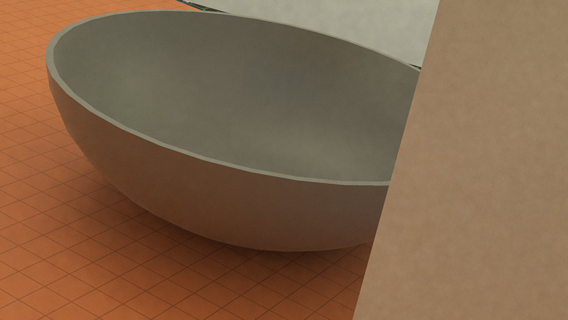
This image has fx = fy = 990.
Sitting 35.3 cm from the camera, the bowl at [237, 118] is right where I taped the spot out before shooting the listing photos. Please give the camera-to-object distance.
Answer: 35.3 cm
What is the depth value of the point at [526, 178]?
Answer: 13.3 cm
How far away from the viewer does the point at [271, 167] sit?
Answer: 33.6 cm
